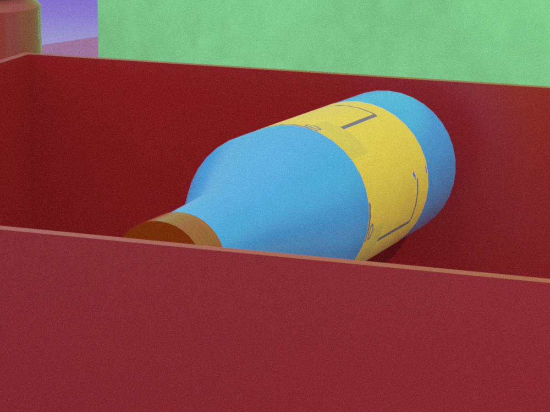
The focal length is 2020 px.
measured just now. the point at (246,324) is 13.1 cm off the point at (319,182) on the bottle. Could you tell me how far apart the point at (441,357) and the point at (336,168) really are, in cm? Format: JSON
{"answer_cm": 16.2}

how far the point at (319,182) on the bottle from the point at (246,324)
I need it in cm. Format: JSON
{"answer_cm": 13.1}

